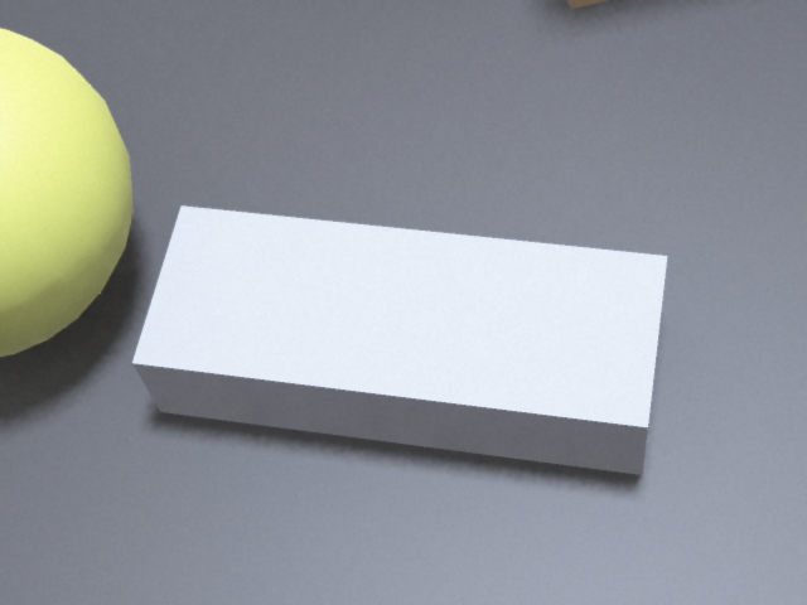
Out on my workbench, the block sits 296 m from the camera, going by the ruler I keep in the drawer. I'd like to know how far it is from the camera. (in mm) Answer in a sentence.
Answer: 296 m can't be right. It looks like about 296 millimeters.
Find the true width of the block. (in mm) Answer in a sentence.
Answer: It's about 46 millimeters across.
